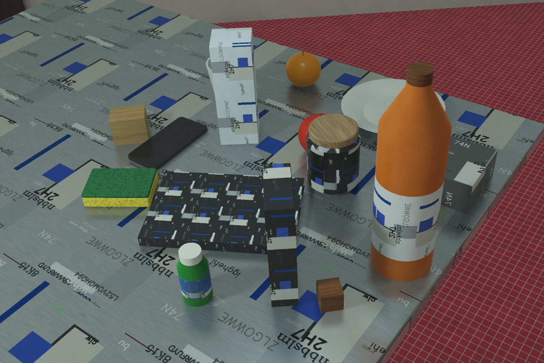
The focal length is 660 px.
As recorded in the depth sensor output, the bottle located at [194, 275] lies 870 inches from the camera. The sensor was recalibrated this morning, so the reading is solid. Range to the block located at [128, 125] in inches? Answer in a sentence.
The block located at [128, 125] sits about 46.4 inches away.
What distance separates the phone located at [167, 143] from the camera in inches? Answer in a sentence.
I'd say 46.8 inches.
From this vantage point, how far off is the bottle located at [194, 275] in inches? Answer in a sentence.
Roughly 34 inches. The 870 inches figure must have the wrong number or unit.
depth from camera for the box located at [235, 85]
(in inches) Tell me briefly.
About 43.7 inches.
